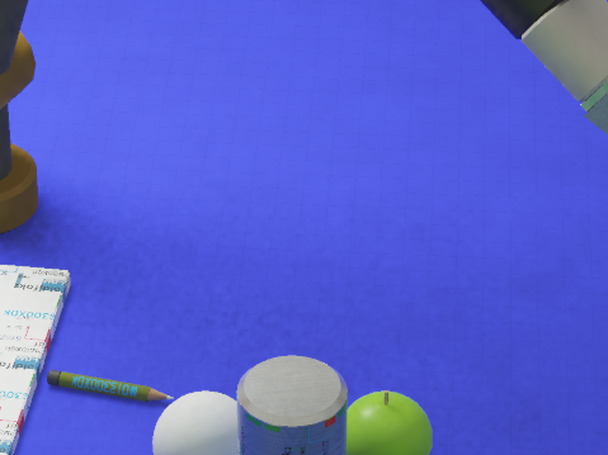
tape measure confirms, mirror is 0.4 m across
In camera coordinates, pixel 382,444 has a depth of 1.74 m.
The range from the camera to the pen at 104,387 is 1.84 m.
